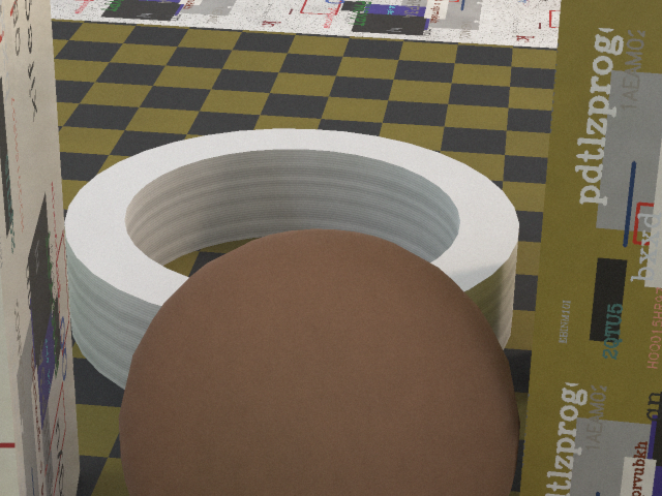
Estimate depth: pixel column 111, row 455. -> 323 mm.
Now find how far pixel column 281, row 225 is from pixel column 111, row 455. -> 105 mm.
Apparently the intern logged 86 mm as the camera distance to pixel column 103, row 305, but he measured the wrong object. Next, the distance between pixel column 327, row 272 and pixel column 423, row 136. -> 226 mm.
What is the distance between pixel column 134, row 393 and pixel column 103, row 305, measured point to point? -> 86 mm.
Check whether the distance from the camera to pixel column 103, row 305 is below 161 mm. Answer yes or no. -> No.
